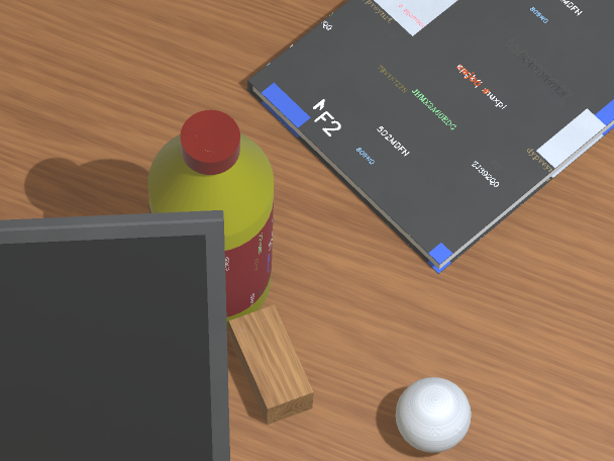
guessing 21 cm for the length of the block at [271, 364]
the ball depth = 150 cm
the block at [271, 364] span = 6 cm
